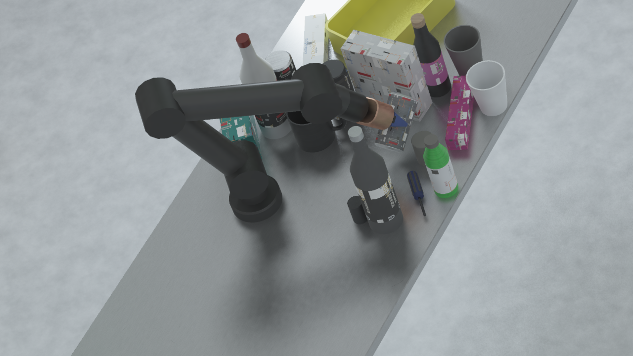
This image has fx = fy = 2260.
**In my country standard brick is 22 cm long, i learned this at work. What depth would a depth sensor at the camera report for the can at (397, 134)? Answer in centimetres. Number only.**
494

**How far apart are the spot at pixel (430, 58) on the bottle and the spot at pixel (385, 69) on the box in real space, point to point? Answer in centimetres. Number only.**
11

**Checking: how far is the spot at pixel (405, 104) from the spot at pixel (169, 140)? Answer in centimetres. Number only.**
162

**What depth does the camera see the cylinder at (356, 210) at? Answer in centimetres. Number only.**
489

